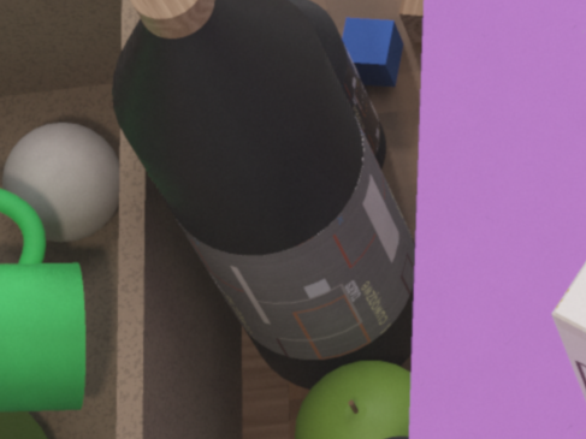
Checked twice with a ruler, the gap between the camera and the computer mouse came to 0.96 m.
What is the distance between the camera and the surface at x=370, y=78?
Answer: 1.55 m
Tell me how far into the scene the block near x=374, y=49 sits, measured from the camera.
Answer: 1.53 m
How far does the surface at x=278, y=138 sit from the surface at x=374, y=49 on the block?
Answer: 0.26 m
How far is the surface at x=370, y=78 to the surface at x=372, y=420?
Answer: 0.21 m
